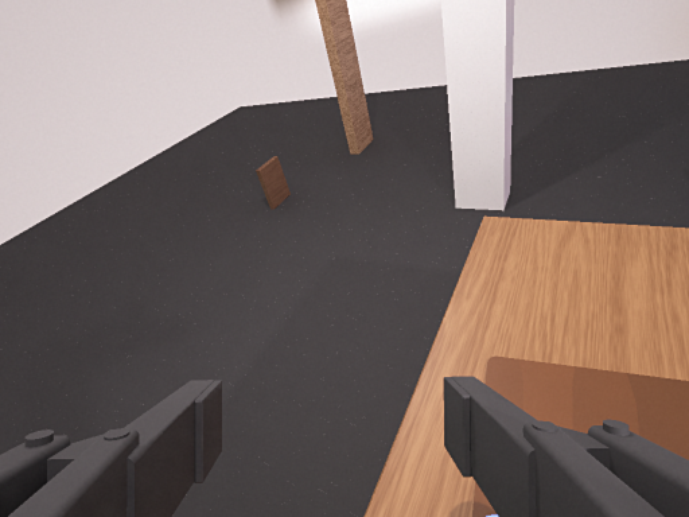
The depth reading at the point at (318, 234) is 242.8 cm.
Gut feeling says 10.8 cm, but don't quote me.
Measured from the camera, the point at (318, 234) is 242.8 cm away.
